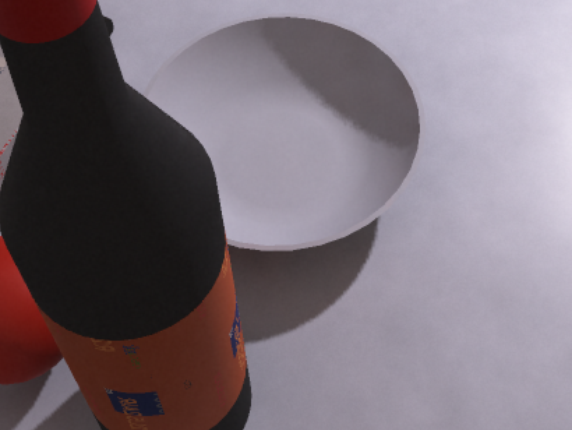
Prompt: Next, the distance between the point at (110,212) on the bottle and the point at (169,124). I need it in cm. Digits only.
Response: 3.8

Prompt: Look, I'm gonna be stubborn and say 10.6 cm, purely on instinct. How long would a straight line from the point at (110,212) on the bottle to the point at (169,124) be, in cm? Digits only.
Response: 3.8

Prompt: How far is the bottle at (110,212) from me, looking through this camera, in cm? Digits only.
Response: 33.3

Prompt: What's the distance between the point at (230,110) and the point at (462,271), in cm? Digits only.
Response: 15.9

